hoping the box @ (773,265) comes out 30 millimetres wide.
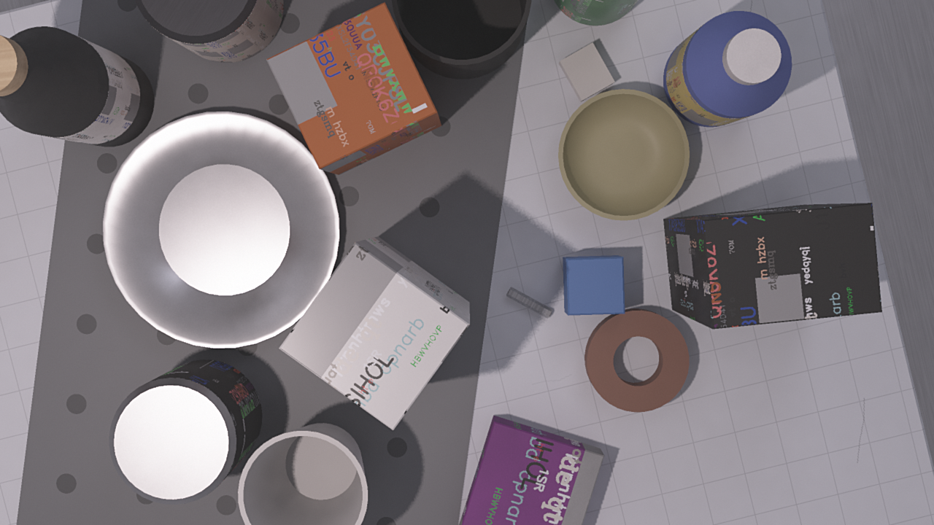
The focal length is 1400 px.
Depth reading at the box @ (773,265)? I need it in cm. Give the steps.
Physical span ≈ 6.1 cm
Endpoints: (767, 209), (778, 321)
Span in the image = √((778 − 767)² + (321 − 209)²) = 113 px
Distance = focal length × physical span / span in the image = 1400 × 6.1 / 113 = 75.6 cm
